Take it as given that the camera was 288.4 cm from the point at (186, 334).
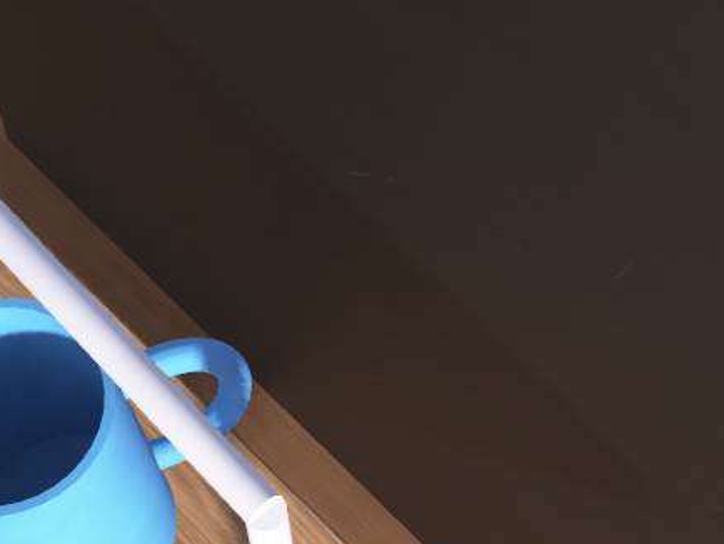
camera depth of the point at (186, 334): 288.4 cm.
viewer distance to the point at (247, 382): 101.6 cm.
